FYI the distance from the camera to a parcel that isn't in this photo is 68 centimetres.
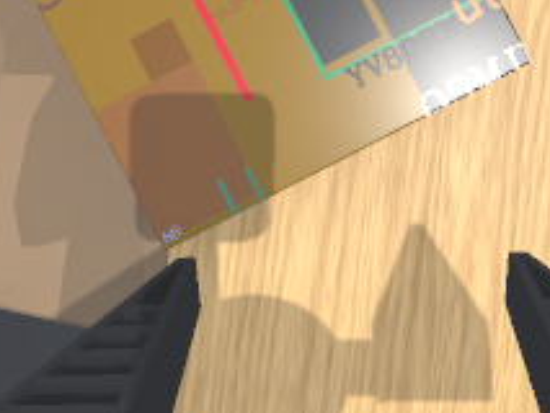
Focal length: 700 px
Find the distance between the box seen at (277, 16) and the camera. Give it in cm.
22 centimetres.
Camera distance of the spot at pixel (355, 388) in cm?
25 centimetres.
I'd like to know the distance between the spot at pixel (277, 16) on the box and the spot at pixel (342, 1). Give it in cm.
2 centimetres.
